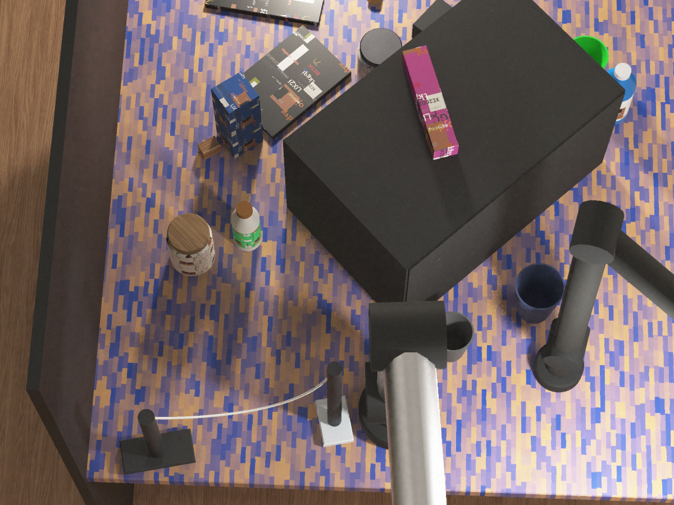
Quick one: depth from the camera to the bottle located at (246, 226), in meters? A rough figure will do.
3.3 m
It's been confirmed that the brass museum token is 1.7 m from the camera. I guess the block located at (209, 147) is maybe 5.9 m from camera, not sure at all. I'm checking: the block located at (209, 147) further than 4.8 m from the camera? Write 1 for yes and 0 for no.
0
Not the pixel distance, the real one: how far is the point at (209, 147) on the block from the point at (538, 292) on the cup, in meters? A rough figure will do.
0.7 m
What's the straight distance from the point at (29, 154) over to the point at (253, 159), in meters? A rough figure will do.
1 m
